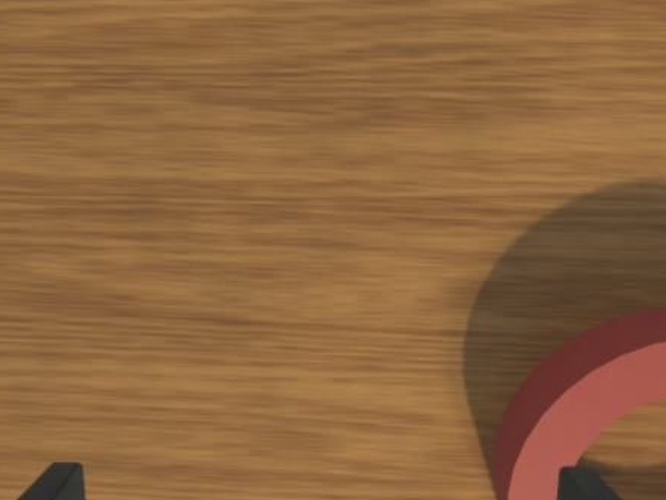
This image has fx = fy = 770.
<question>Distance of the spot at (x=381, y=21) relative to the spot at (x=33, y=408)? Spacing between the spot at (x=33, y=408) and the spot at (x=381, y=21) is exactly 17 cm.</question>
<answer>17 cm</answer>
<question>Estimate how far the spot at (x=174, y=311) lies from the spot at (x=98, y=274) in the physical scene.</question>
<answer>2.7 cm</answer>
